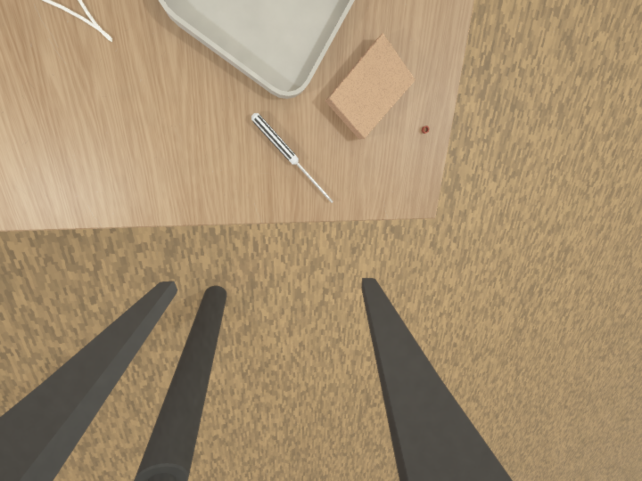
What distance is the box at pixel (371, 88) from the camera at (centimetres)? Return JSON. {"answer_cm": 32.9}
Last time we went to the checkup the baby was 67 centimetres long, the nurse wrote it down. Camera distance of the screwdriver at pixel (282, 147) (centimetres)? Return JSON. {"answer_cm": 33.6}
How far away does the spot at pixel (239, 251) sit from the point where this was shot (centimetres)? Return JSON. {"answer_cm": 103.3}
